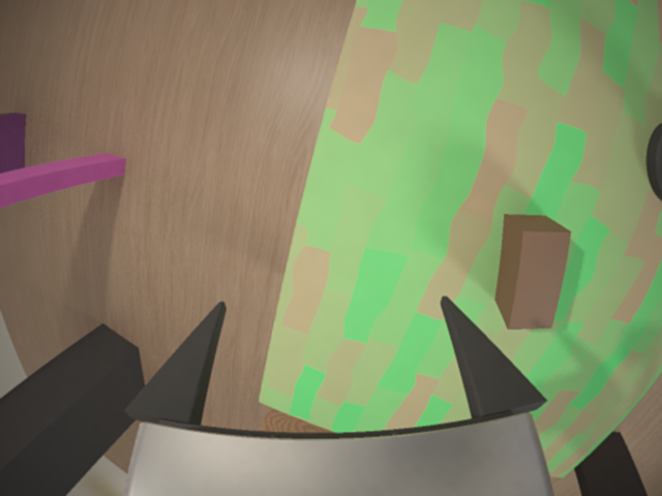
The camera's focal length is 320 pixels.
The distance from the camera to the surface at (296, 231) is 0.317 m.
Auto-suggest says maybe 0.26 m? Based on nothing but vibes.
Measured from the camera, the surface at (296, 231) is 0.317 m away.
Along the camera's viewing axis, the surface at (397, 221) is 0.288 m out.
